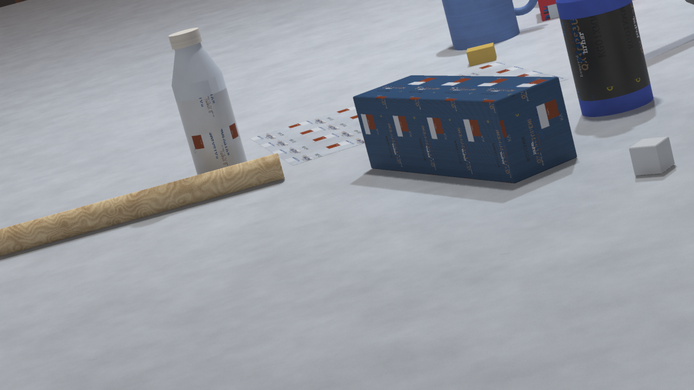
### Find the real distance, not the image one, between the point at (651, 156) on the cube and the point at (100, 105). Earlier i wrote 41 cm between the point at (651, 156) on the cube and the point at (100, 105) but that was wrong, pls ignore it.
128 cm

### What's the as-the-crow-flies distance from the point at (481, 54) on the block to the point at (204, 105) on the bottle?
43 cm

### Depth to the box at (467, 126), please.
137 cm

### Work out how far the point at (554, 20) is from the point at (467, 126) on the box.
74 cm

